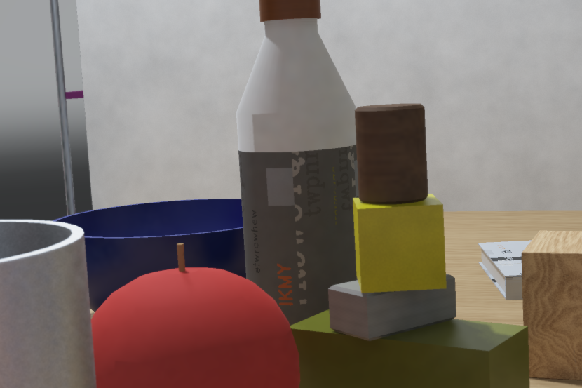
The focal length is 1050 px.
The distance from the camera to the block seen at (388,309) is 42.6cm.
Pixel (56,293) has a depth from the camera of 26cm.
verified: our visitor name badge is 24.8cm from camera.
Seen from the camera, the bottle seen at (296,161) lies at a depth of 49.4cm.
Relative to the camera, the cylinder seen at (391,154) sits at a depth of 41.9cm.
